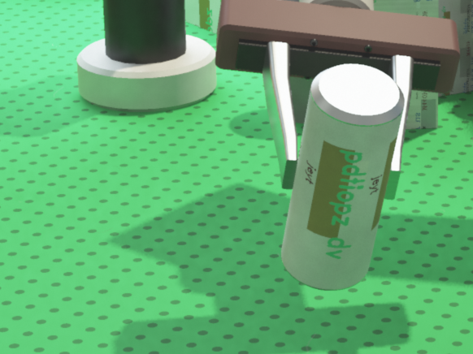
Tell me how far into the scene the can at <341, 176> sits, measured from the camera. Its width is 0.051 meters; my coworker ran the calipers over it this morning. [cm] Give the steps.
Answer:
True span: about 5.1 cm (your figure)
Endpoints: (297, 168), (386, 186)
Span in the image = sqrt((386 - 297)^2 + (186 - 168)^2) = 91 px
Focal length: about 1840 px
Depth = focal length * true span / span in the image = 1840 * 5.1 / 91 = 103.1 cm
